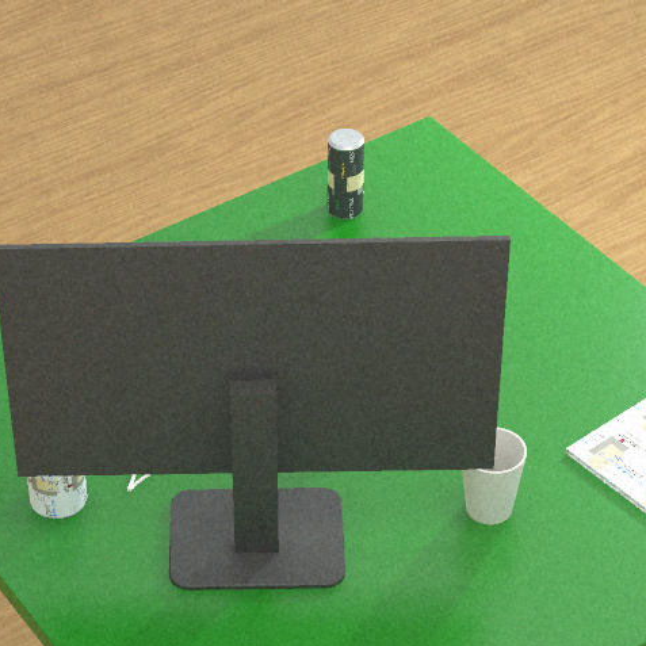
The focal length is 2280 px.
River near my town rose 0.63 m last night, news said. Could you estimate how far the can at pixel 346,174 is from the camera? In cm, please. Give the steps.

Actual size ≈ 13.8 cm
Endpoints: (346, 129), (346, 218)
Apparent size = 218 − 129 = 89 px
Depth = focal length × actual size / apparent size = 2280 × 13.8 / 89 = 353.5 cm
